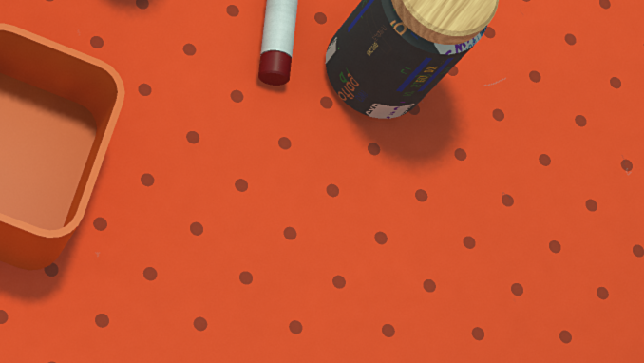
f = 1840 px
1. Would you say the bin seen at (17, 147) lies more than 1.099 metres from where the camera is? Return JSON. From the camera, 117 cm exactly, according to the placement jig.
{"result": true}
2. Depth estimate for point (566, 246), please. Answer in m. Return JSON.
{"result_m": 1.28}
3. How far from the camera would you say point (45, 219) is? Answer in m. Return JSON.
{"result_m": 1.159}
